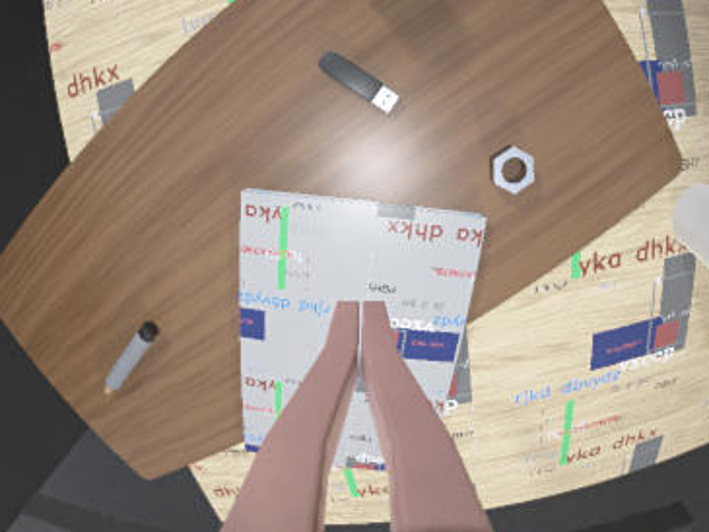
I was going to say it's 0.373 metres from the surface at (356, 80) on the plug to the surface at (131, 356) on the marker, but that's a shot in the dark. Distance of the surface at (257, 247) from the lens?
~0.285 metres
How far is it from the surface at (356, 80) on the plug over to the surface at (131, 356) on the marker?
~0.275 metres
